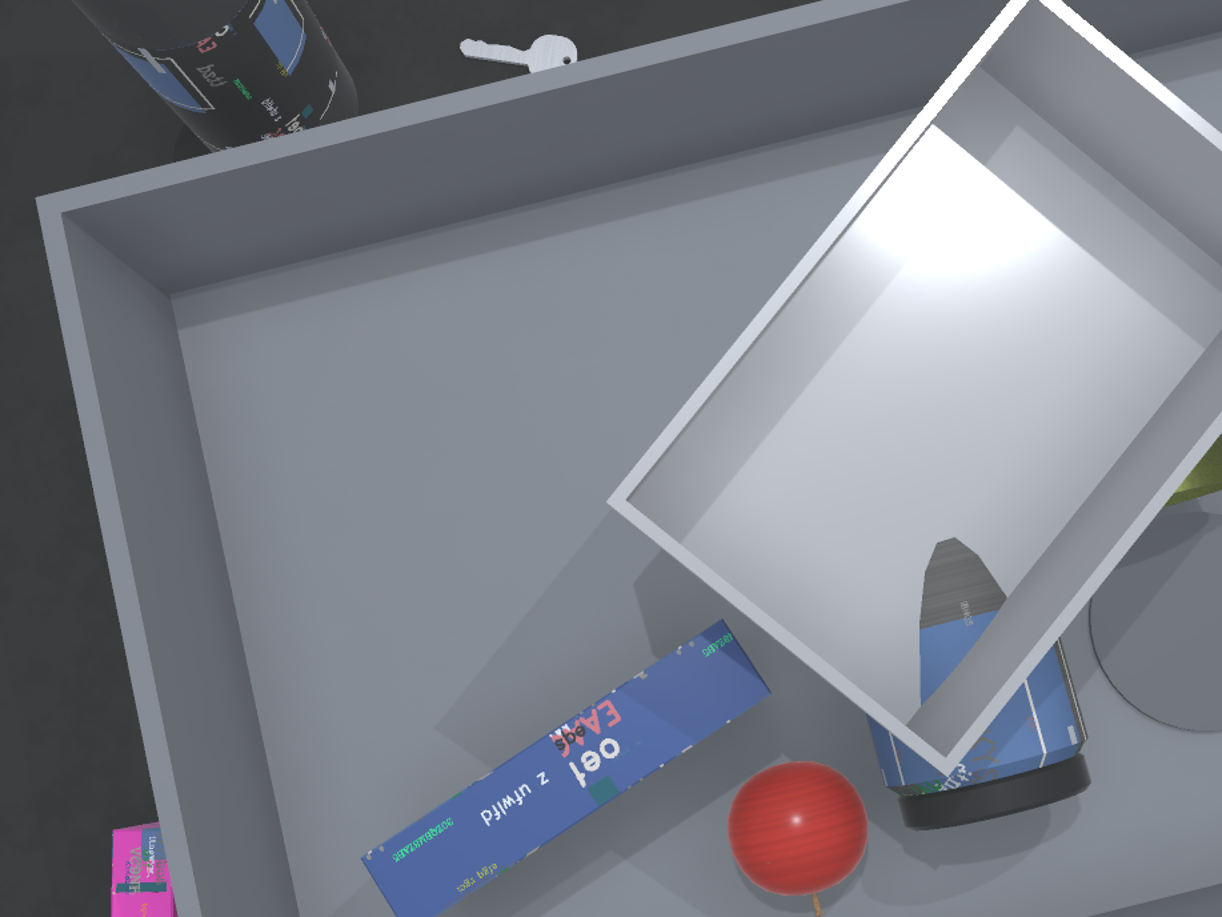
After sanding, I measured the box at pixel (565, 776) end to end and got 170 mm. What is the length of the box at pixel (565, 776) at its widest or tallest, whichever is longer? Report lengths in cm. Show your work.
Real span ≈ 17.0 cm (from the question)
There's nothing to calculate: the length is 17.0 cm.
